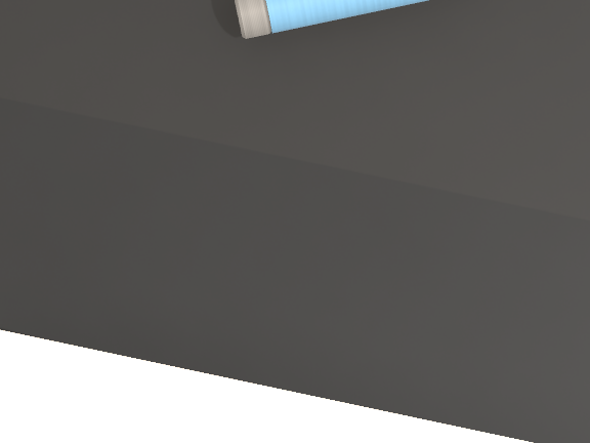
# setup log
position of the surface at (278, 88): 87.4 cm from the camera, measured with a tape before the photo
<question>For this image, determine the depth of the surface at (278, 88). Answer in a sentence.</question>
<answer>The depth is 87.4 cm.</answer>
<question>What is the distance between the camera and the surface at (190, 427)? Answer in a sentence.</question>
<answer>The depth is 39.3 cm.</answer>
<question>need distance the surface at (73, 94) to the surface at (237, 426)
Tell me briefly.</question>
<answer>Straight line: 49.2 cm.</answer>
